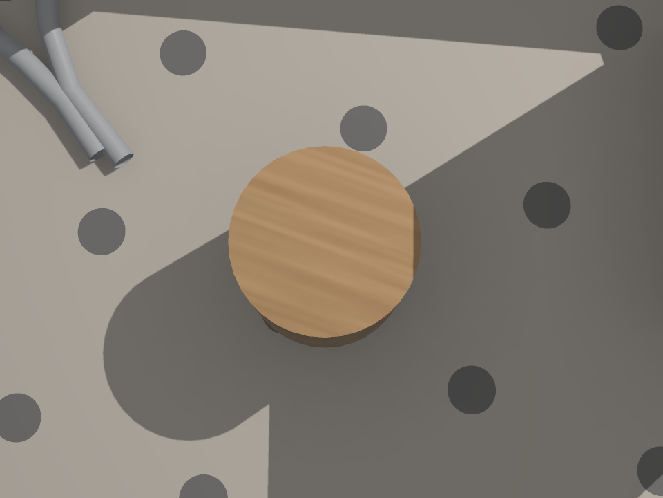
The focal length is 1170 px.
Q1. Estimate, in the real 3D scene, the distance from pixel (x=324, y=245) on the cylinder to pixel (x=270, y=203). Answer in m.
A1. 0.016 m

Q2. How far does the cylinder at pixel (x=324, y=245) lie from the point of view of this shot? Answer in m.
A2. 0.276 m

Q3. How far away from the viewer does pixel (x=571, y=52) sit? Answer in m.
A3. 0.337 m

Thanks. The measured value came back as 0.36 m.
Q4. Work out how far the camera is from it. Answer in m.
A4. 0.36 m

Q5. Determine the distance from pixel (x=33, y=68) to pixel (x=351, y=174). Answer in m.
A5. 0.115 m

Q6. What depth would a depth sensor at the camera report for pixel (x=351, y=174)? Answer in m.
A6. 0.297 m

